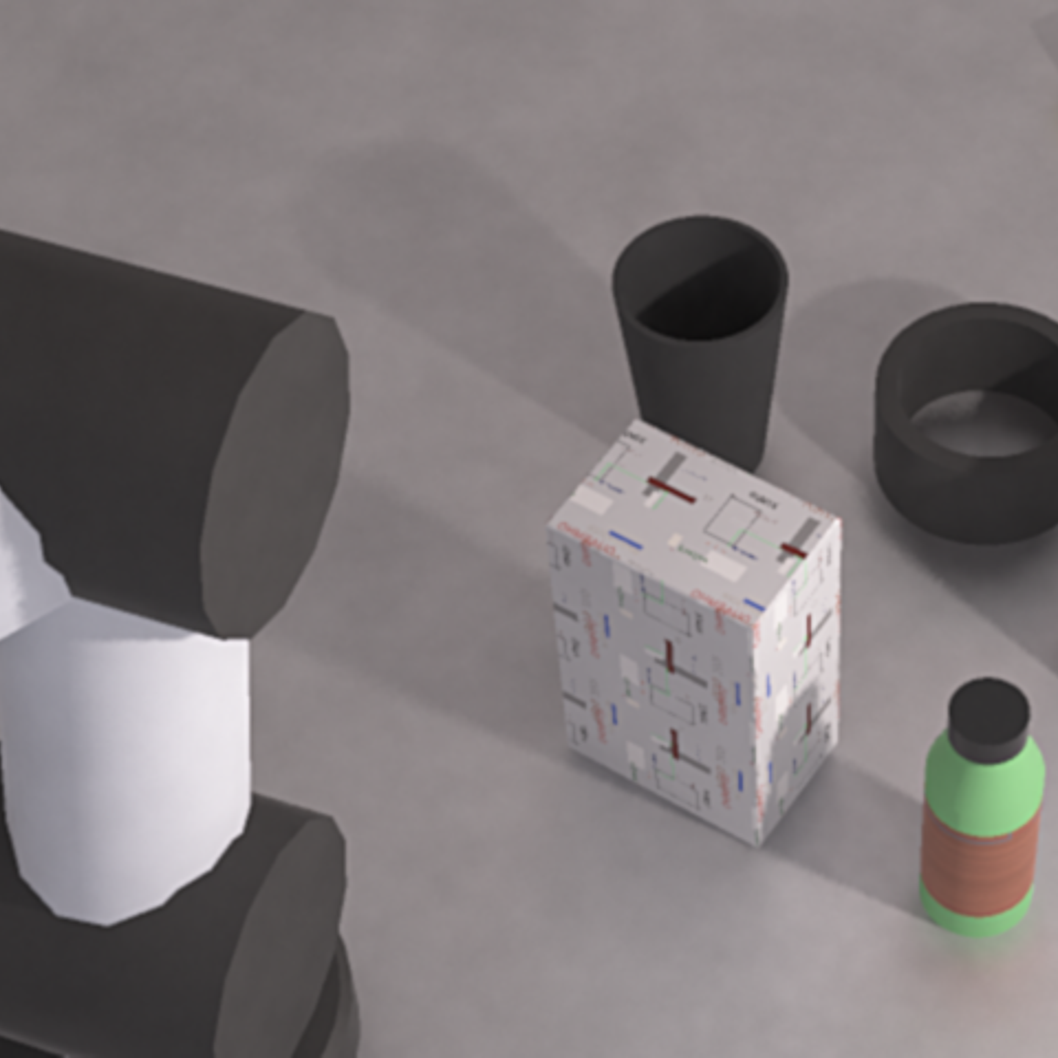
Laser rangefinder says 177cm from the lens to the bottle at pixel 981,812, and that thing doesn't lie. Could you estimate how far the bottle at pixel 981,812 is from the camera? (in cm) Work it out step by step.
Distance = 177.0 cm (your figure)
So the depth is 177.0 cm.
